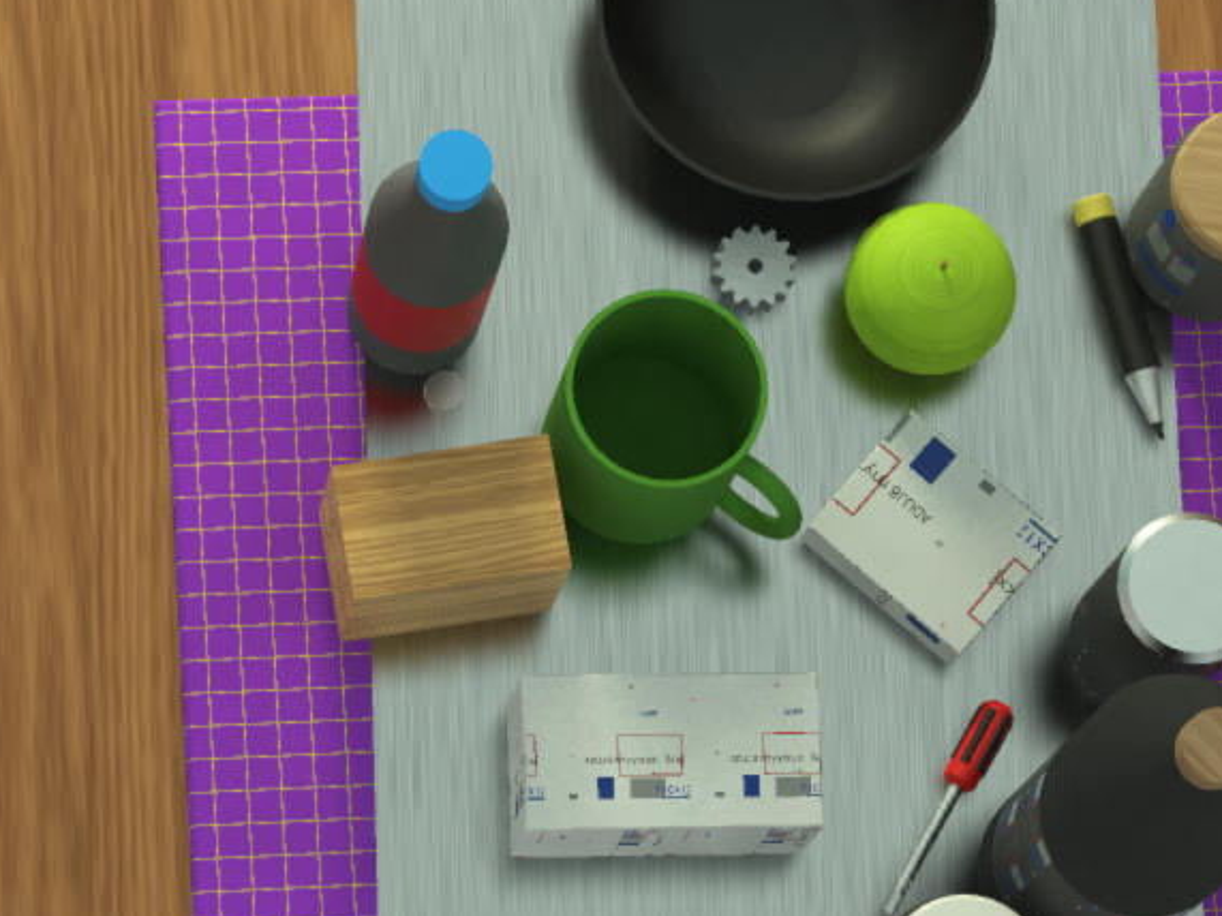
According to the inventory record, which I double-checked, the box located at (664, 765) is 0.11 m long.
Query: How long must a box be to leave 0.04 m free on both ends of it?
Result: That comes to 0.19 m.
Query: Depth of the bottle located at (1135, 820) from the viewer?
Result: The depth is 1.95 m.
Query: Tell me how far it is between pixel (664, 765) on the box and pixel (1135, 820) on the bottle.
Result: It comes to 0.21 m.
